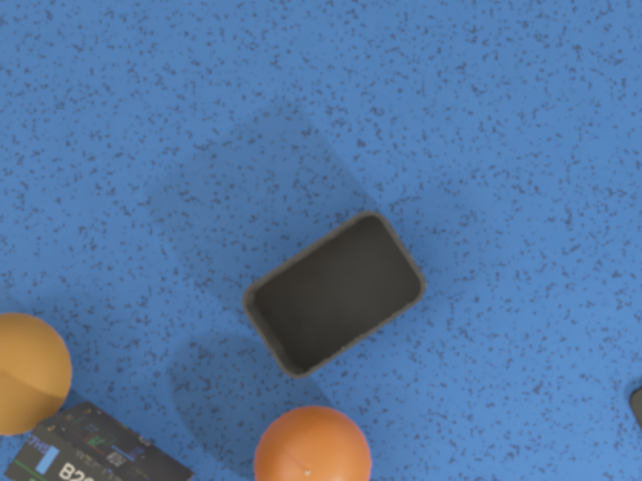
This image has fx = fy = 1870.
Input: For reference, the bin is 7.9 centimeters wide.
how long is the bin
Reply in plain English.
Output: 12.5 centimeters end to end.
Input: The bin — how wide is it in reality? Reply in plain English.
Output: 7.9 centimeters
